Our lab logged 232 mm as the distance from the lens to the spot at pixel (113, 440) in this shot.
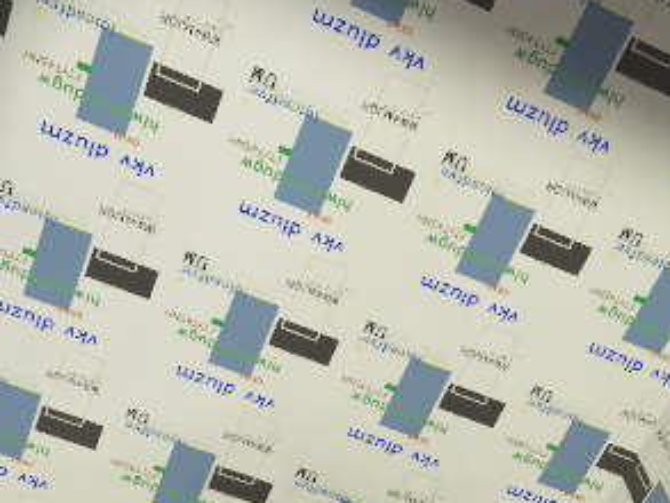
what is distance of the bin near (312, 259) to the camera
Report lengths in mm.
Depth: 212 mm.
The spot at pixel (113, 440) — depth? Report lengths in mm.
232 mm, going by the figure you gave.
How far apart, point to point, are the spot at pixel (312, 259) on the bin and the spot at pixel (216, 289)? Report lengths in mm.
Straight line: 25 mm.
